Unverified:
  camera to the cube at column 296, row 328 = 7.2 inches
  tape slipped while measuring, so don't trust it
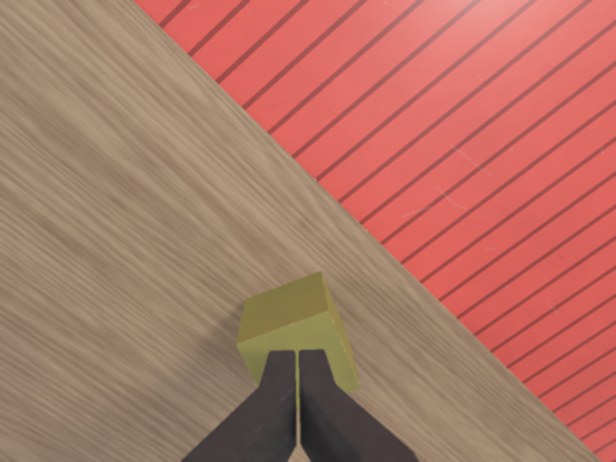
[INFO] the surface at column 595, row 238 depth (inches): 7.1
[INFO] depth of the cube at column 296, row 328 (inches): 5.7
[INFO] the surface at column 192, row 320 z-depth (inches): 7.2
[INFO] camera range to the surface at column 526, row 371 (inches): 7.9
